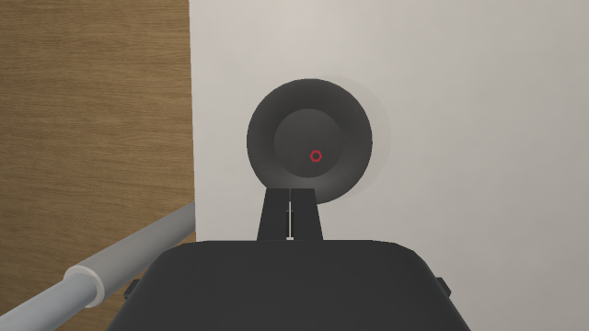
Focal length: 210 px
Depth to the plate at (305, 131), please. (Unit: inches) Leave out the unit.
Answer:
12.5
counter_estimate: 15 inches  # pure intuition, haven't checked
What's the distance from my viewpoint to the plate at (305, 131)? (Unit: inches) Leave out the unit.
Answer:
12.5
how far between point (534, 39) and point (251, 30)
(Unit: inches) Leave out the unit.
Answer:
14.4
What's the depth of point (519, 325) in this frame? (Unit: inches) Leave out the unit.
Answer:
12.8
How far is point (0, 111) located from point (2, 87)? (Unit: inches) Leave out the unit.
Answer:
5.9
